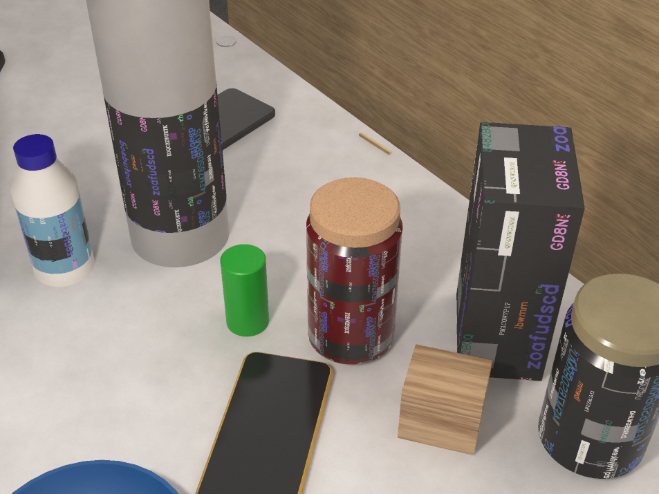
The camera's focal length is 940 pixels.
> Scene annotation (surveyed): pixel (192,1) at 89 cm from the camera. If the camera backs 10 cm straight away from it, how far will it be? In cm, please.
99 cm
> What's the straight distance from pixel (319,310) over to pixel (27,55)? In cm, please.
roughly 74.3 cm
